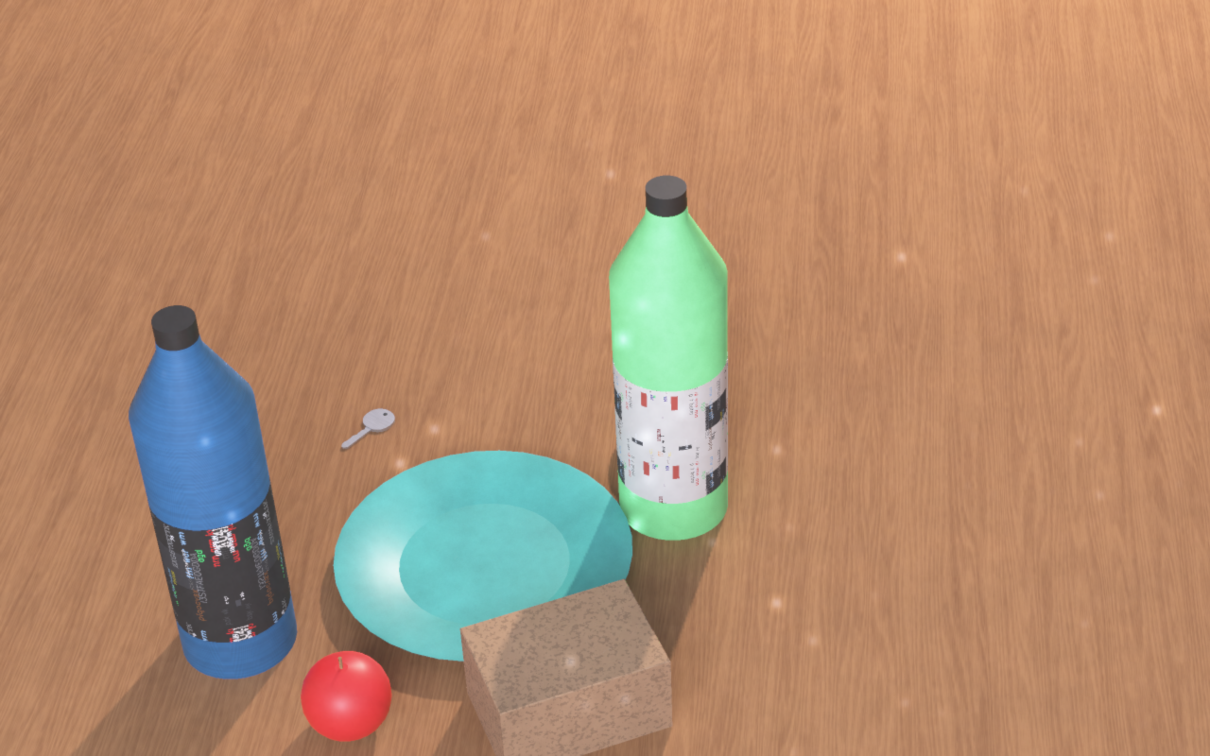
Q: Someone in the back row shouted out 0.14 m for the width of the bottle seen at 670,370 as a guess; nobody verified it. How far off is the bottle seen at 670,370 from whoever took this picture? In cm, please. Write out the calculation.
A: Actual size ~ 8.7 cm
Opposite edges: (612, 359), (727, 356)
Size in the image = sqrt((727 - 612)**2 + (359 - 356)**2) = 115 px
Focal length ~ 2210 px
Distance = focal length * actual size / size in the image = 2210 * 8.7 / 115 = 167.2 cm
